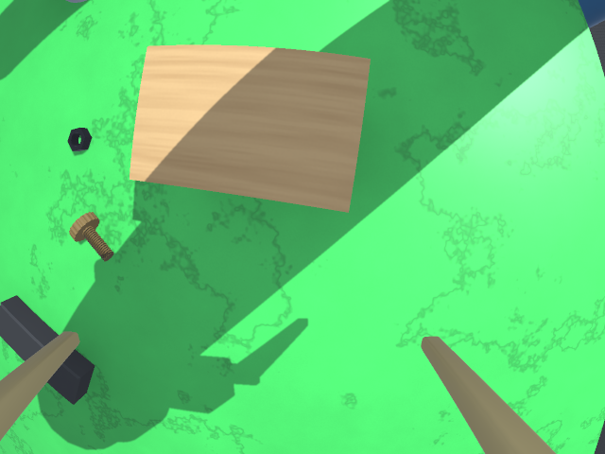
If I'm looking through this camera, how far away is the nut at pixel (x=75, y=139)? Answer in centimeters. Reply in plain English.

Measured from the camera, the nut at pixel (x=75, y=139) is 16.9 cm away.

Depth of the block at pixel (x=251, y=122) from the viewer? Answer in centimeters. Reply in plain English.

The camera sees the block at pixel (x=251, y=122) at a depth of 9.7 cm.

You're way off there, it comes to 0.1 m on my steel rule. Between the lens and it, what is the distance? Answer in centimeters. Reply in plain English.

The range from the camera to the block at pixel (x=251, y=122) is 10 cm.

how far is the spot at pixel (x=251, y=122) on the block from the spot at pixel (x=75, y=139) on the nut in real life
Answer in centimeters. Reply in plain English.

The spot at pixel (x=75, y=139) on the nut and the spot at pixel (x=251, y=122) on the block are 14.4 cm apart.

